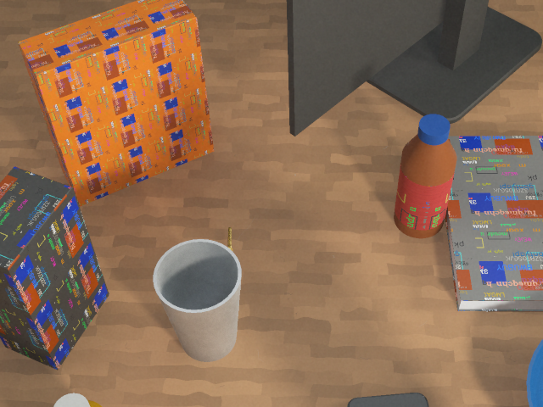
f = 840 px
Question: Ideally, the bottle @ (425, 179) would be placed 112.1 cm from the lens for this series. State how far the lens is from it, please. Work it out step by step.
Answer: Actual size ≈ 5.3 cm
Edges: (400, 172), (452, 179)
Size in pixels = √((452 - 400)² + (179 - 172)²) = 52 px
Depth = focal length × actual size / size in pixels = 840 × 5.3 / 52 = 85.6 cm
